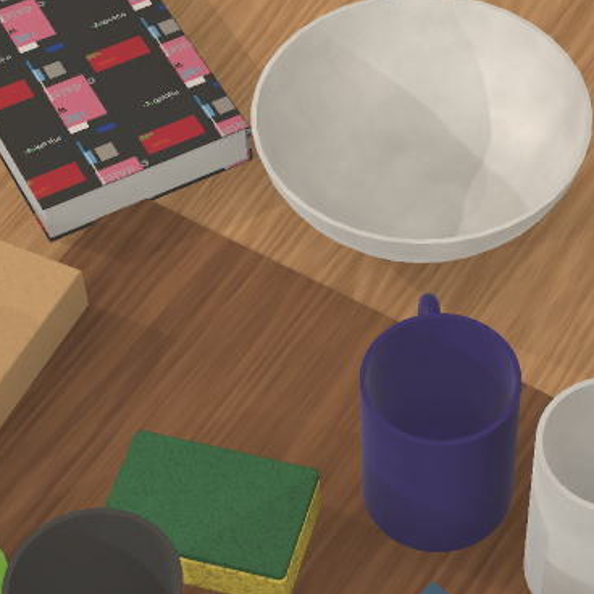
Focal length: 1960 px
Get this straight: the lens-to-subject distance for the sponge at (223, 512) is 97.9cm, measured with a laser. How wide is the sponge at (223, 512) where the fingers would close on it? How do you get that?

Distance ≈ 97.9 cm (given)
Opposite edges: (194, 585), (226, 448)
Apparent size = √((226 − 194)² + (585 − 448)²) = 141 px
Physical size = distance × apparent size ÷ focal length = 97.9 × 141 ÷ 1960 = 7.0 cm
